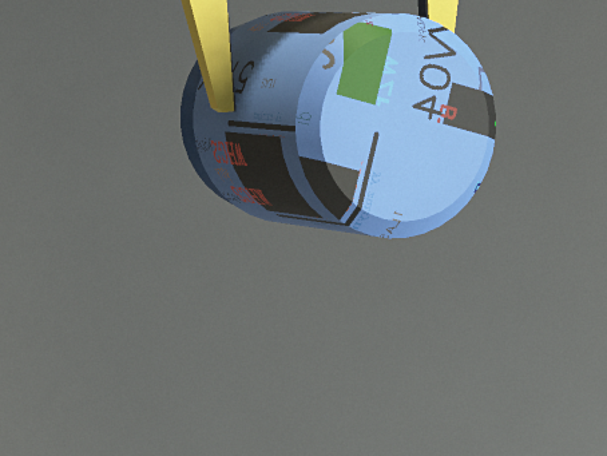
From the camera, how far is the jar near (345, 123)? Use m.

The camera is 1.169 m from the jar near (345, 123).

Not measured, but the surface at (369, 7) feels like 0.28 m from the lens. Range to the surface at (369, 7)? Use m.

It's roughly 2.638 m from the lens.

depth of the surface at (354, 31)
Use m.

The camera is 1.173 m from the surface at (354, 31).

